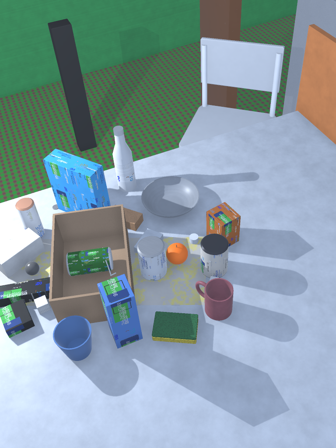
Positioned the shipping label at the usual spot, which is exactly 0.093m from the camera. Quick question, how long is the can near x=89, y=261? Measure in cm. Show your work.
Depth ≈ 130.5 cm
Opposite edges: (66, 264), (112, 258)
Span in the image = √((112 − 66)² + (264 − 258)²) = 46 px
Focal length ≈ 480 px
True span = depth × span in the image ÷ focal length = 130.5 × 46 ÷ 480 = 12.5 cm
